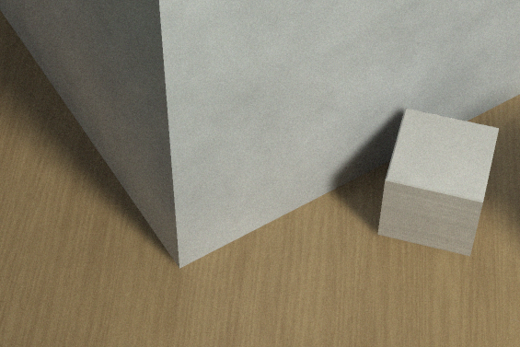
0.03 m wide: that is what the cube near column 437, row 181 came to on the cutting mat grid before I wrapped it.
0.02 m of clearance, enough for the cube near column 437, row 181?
no
